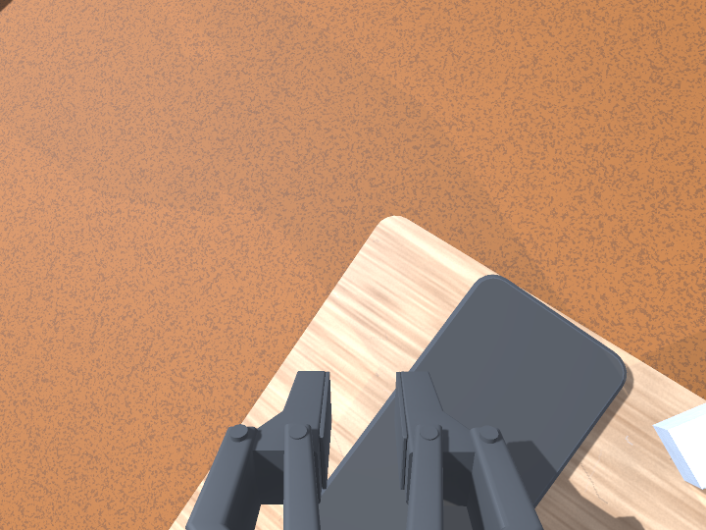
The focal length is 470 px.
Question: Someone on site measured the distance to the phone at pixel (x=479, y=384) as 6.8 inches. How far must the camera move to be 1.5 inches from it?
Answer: It works out to 5.3 inches.

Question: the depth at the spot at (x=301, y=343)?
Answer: The spot at (x=301, y=343) sits 7.7 inches from the camera.

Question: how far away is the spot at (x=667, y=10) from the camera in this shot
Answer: Relative to the camera, the spot at (x=667, y=10) sits at a depth of 7.7 inches.

